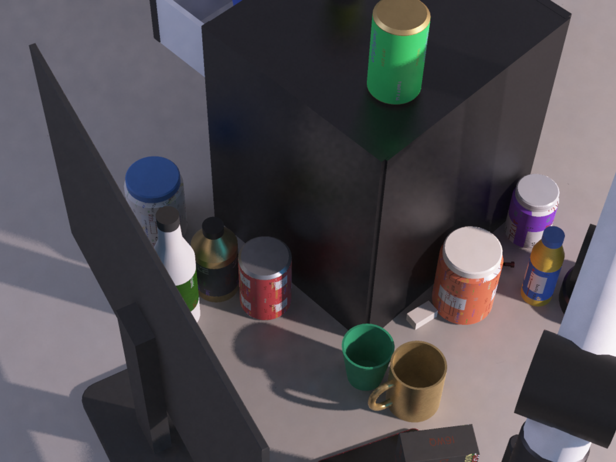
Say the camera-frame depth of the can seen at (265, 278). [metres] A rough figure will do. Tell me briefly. Somewhere near 1.7m.
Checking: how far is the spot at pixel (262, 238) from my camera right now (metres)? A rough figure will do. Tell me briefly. About 1.7m from the camera.
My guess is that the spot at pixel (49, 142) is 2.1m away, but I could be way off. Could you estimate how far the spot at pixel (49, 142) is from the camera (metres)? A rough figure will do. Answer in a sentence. Its depth is about 1.9m.
